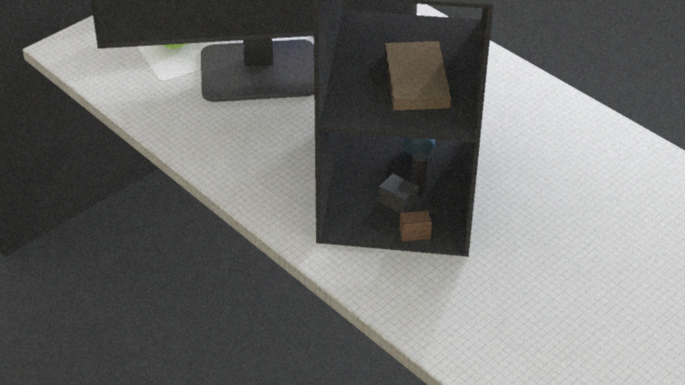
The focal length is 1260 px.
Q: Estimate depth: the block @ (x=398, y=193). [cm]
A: Approx. 206 cm.
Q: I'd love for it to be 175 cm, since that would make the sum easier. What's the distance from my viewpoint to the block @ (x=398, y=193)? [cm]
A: Approx. 206 cm.
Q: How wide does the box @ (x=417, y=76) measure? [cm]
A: Approx. 9 cm.
